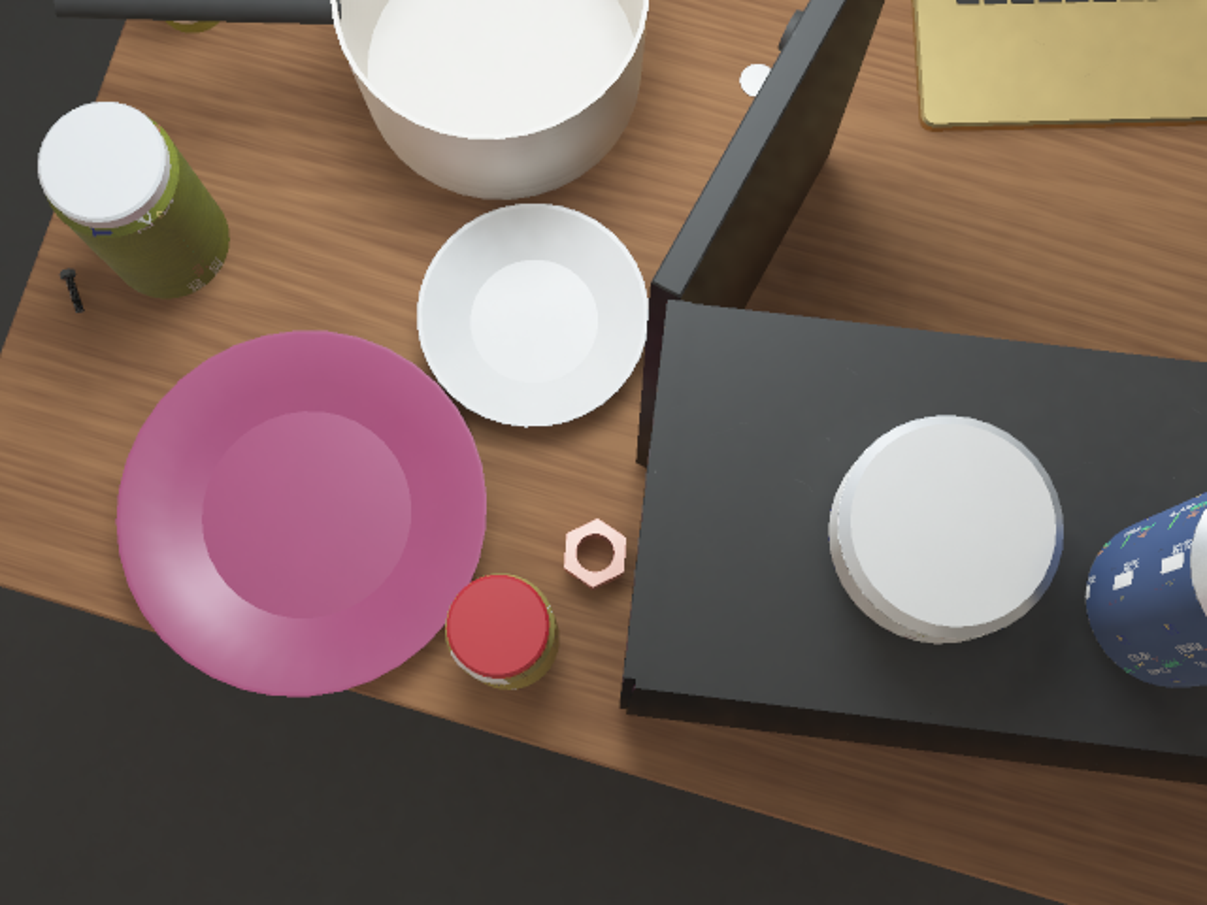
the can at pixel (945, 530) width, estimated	9 cm.
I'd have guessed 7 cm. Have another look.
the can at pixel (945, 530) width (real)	9 cm.
